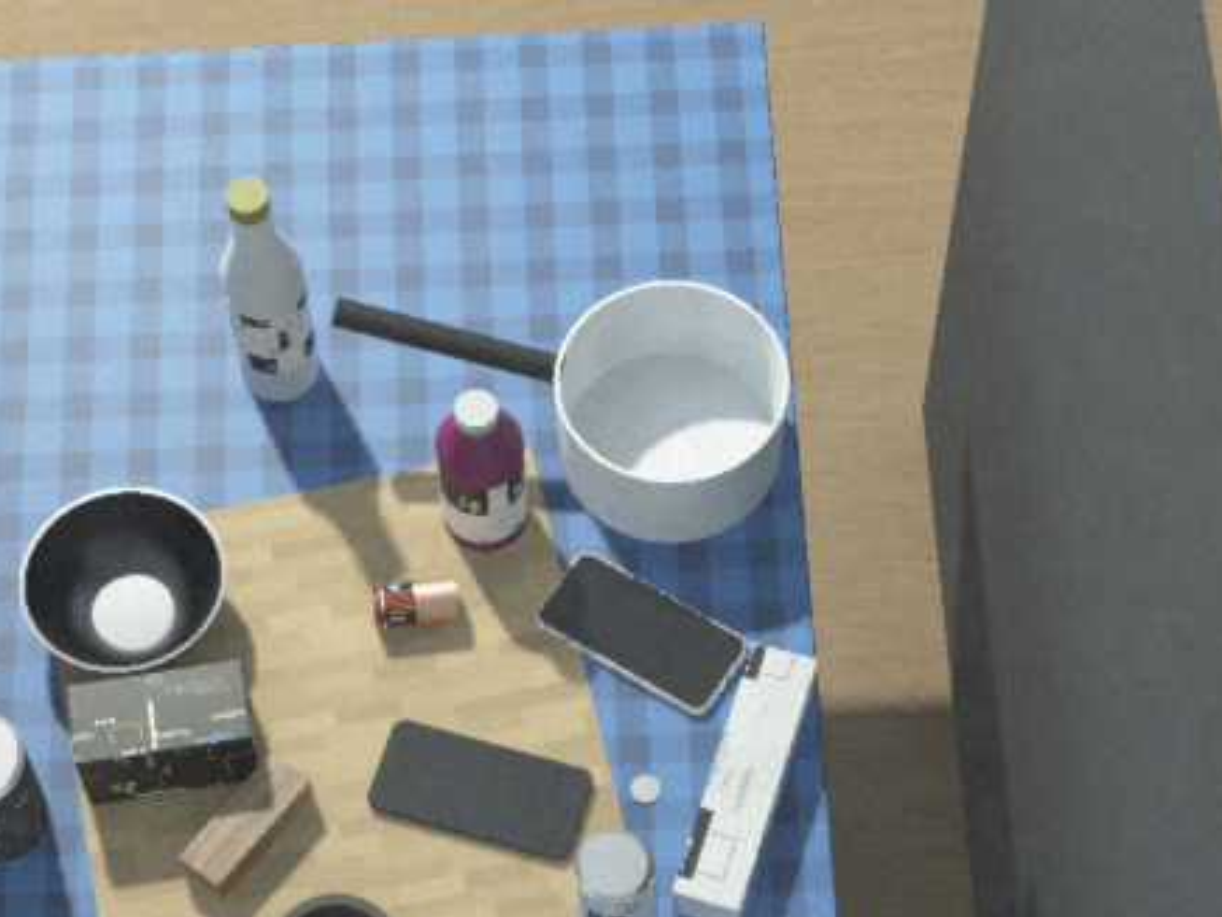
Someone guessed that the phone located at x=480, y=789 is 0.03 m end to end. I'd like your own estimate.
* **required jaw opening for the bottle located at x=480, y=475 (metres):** 0.06
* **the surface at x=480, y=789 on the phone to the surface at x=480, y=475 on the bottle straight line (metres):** 0.22
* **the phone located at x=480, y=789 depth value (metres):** 2.24
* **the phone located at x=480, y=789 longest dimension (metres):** 0.15
